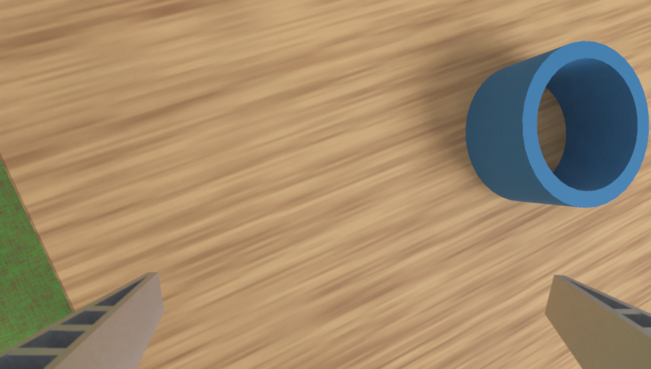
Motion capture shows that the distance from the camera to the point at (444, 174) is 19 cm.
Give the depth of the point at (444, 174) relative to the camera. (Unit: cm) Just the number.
19
